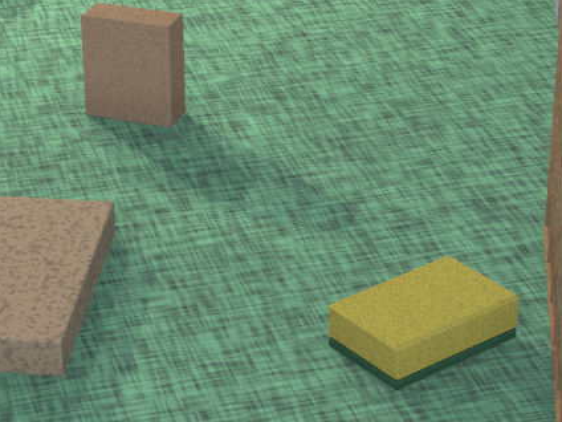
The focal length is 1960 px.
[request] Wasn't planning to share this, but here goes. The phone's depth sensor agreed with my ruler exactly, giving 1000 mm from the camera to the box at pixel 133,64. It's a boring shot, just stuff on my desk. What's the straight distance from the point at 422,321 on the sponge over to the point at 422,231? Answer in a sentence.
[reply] Measured point to point, the point at 422,321 on the sponge and the point at 422,231 are 115 mm apart.
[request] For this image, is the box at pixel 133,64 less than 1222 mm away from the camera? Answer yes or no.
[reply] yes
